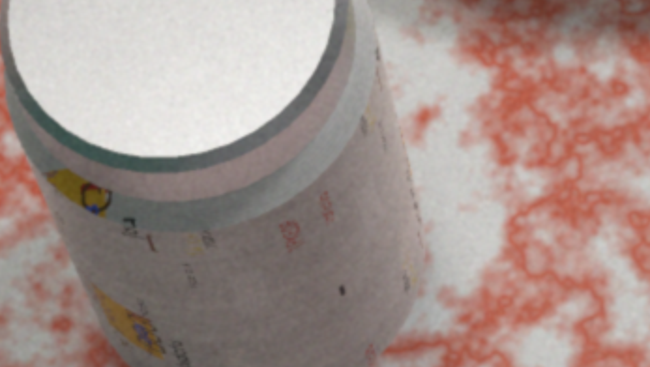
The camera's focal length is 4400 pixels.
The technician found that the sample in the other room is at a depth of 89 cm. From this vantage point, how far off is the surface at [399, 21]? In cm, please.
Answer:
83.2
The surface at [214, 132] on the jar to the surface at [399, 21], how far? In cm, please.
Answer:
13.1
